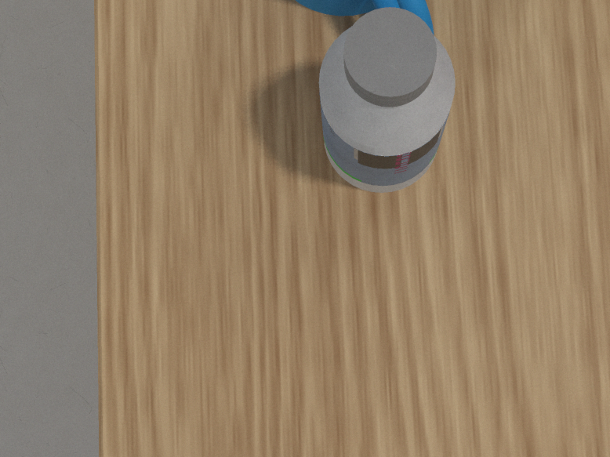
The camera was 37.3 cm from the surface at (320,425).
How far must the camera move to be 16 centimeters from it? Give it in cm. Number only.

21.3

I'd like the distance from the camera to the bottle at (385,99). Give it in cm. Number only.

30.1

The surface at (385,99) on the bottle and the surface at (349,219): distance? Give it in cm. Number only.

8.6

